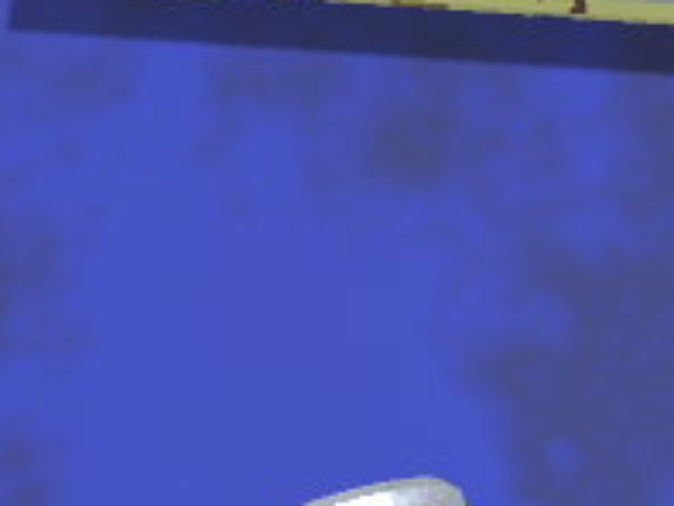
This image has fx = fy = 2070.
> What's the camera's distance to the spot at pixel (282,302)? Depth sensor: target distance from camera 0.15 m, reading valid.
0.15 m.
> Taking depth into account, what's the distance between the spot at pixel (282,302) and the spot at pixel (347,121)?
0.015 m.
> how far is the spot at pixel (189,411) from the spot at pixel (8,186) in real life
0.021 m.
